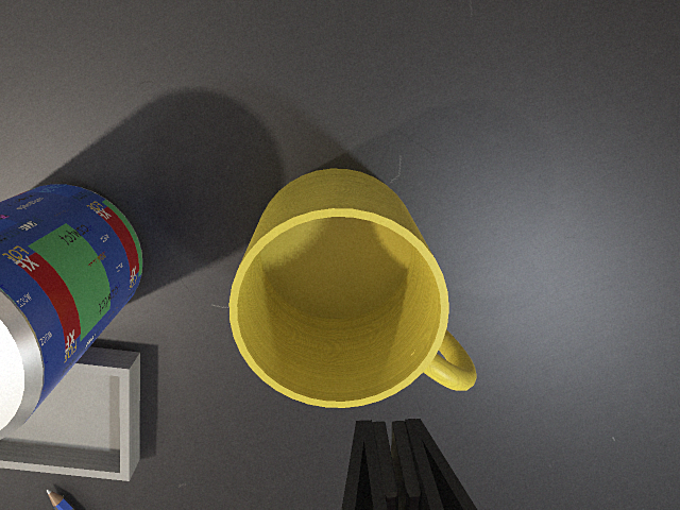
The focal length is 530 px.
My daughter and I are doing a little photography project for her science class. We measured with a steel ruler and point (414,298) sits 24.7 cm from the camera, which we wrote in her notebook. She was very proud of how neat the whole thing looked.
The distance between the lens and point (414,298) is 24.7 cm.
